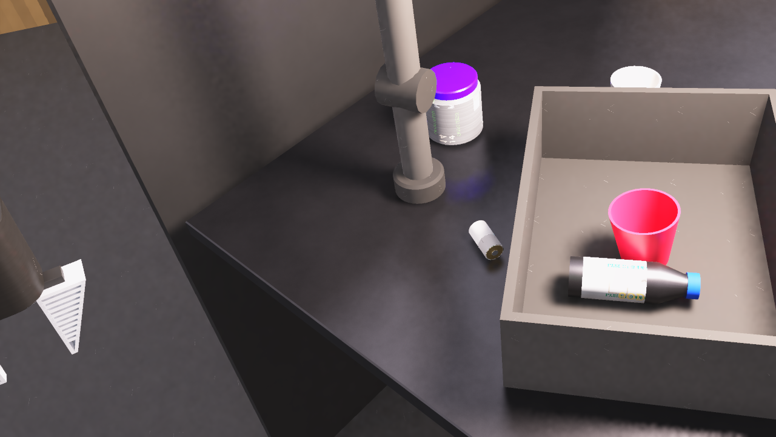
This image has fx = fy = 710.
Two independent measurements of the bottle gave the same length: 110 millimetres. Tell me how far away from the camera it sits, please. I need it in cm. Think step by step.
True size = 11.0 cm (your figure)
Edge pixels: (569, 276), (700, 286)
Size in pixels = √((700 − 569)² + (286 − 276)²) = 131 px
Distance from the camera = focal length × true size / size in pixels = 710 × 11.0 / 131 = 59.6 cm
